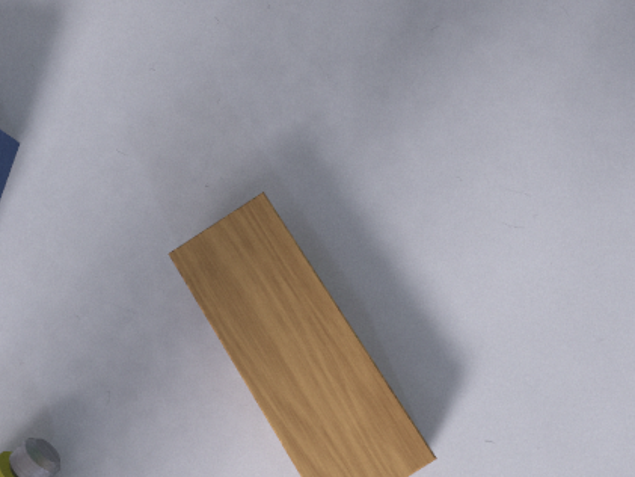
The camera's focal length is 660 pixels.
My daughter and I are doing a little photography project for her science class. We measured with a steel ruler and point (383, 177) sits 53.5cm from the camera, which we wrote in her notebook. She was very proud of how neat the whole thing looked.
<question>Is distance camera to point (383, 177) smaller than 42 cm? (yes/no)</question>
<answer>No</answer>
